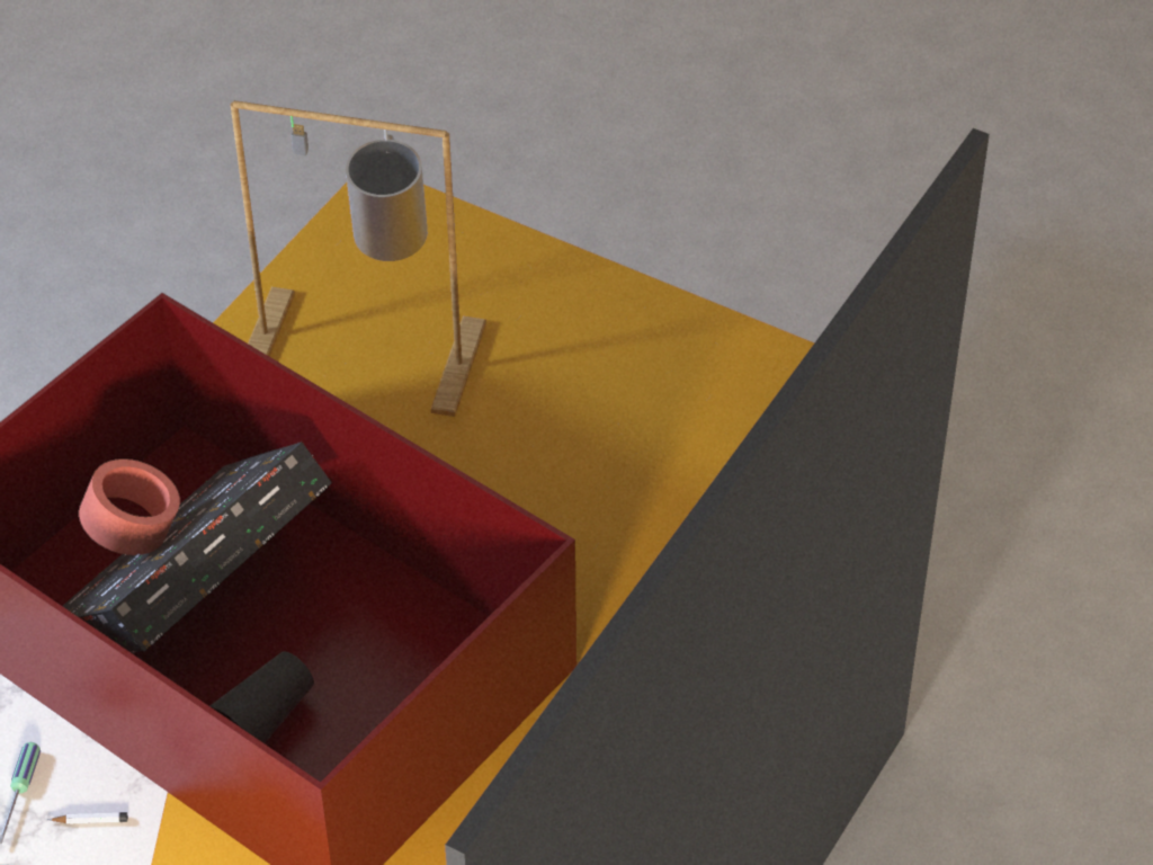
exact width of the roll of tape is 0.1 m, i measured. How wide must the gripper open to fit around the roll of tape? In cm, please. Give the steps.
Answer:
Real size ≈ 10.0 cm (as stated)
No estimate is needed, so the answer is 10.0 cm.
